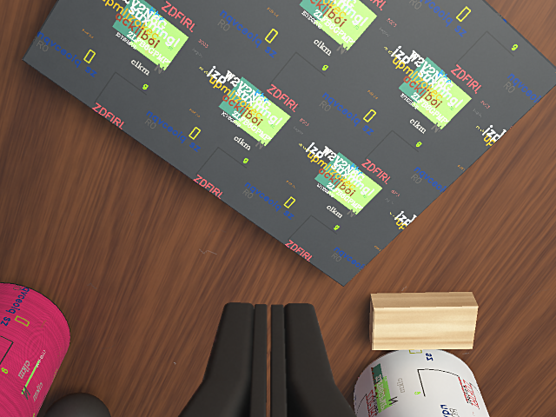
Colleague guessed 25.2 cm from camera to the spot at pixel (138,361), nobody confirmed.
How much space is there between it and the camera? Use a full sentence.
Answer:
The distance from the camera to the spot at pixel (138,361) is 37.9 cm.
